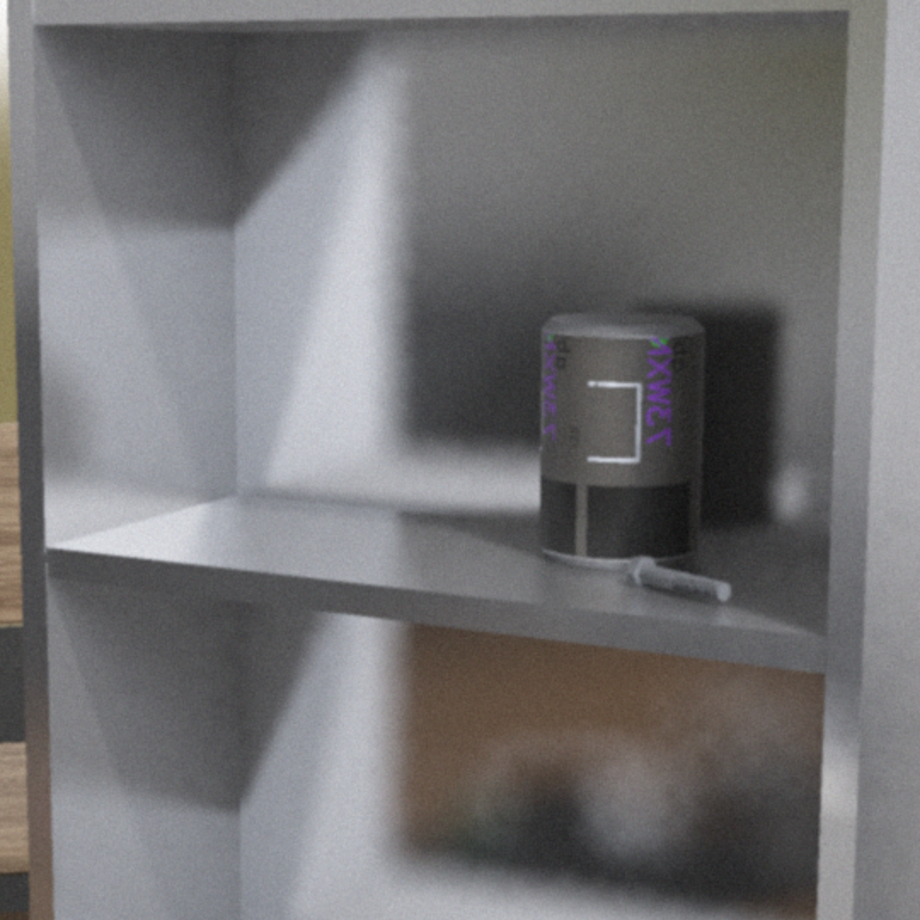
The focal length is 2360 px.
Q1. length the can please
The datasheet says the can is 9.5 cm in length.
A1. It's 9.5 cm long.

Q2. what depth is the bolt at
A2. It's 83.3 cm away.

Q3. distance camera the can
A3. The camera is 86.1 cm from the can.

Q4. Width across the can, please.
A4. 5.9 cm

